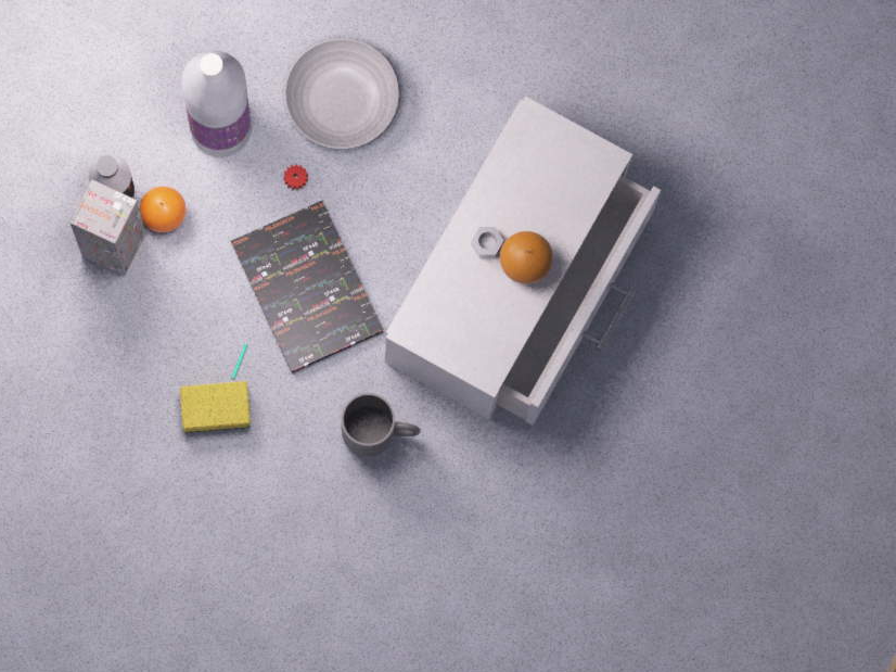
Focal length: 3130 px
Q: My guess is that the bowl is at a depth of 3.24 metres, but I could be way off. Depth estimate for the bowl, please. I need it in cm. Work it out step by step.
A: Real span ≈ 16.0 cm
Edge pixels: (301, 54), (380, 132)
Span in the image = √((380 - 301)² + (132 - 54)²) = 111 px
Depth = focal length · real span / span in the image = 3130 · 16.0 / 111 = 451.2 cm
